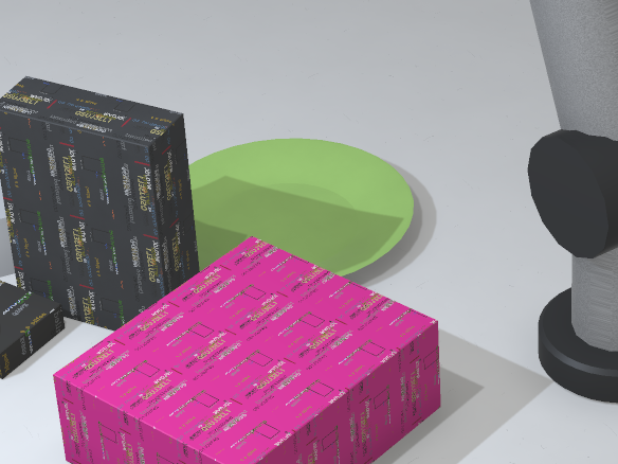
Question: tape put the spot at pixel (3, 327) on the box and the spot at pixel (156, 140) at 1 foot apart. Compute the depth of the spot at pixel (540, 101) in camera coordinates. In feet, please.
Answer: 10.2 feet from the camera.

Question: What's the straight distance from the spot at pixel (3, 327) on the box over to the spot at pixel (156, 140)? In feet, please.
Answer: 1 foot

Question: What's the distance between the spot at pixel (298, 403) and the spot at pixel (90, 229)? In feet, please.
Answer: It comes to 1.3 feet.

